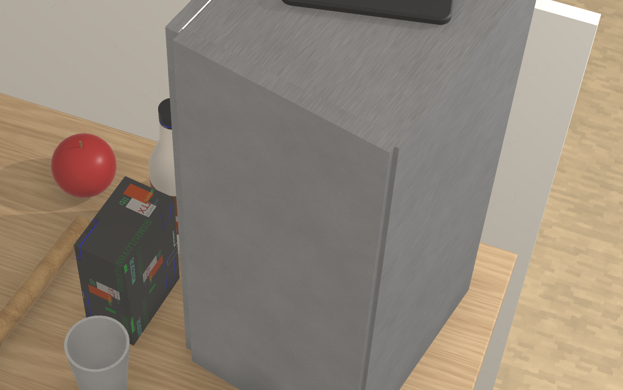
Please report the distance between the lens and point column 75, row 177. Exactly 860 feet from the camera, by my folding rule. That 860 feet doesn't fit this picture. I'd estimate 5.5 feet.
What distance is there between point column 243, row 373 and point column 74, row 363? 0.6 feet
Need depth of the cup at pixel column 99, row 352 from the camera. 5.1 feet
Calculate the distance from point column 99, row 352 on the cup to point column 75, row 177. 0.8 feet
